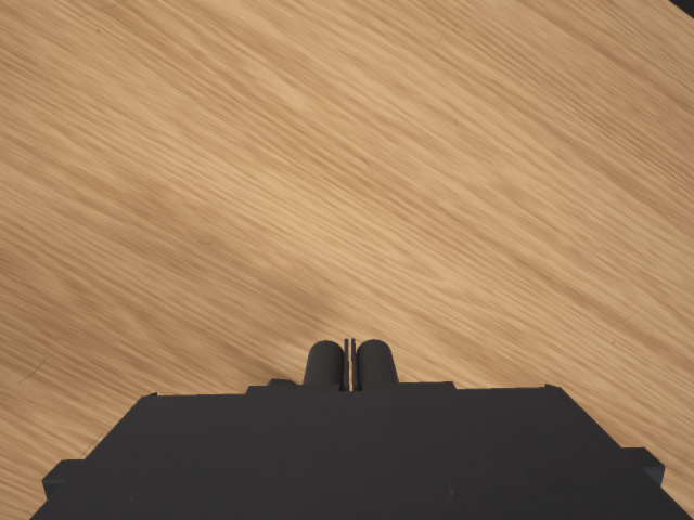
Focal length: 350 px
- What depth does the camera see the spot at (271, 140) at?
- 6 in
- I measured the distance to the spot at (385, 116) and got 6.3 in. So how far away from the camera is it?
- 6.3 in
